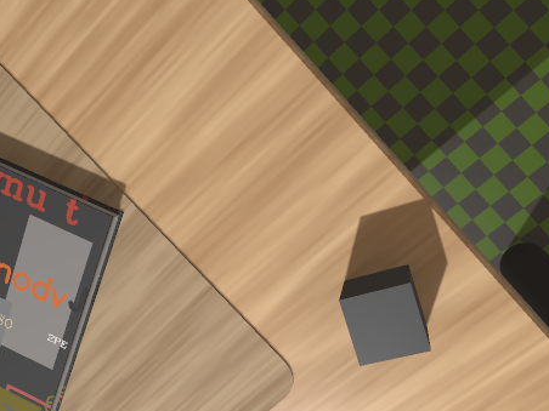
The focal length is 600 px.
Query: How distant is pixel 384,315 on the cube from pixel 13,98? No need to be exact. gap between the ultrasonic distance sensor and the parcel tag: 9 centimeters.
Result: 20 centimeters
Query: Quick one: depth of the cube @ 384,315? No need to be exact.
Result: 24 centimeters
